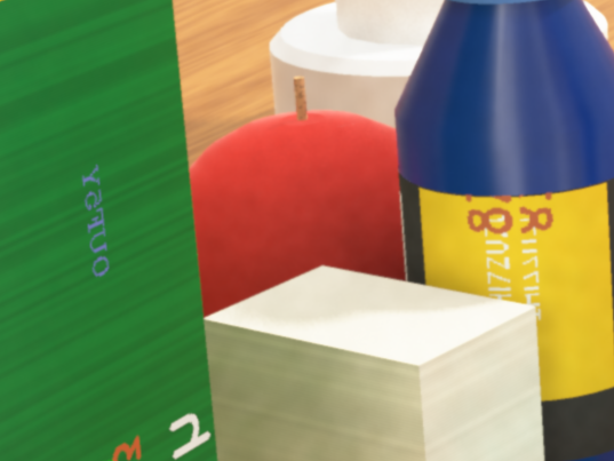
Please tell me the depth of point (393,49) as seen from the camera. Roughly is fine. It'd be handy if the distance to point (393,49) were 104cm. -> roughly 83cm
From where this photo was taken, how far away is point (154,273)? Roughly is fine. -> roughly 41cm
